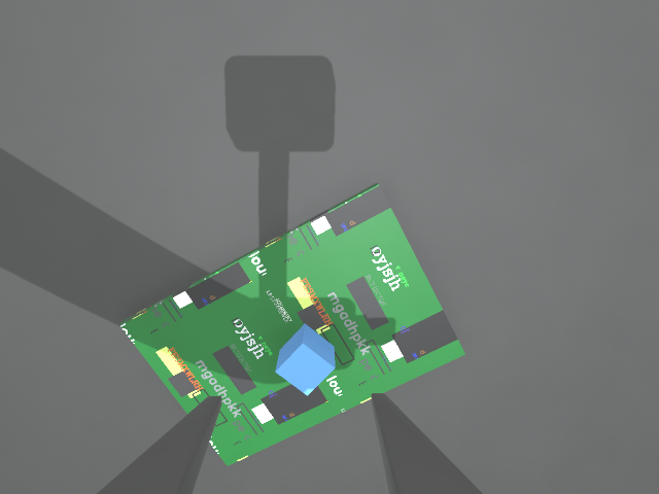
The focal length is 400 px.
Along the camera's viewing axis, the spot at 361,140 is 25.4 centimeters out.
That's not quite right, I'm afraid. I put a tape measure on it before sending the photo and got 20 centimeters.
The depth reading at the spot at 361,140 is 20 centimeters.
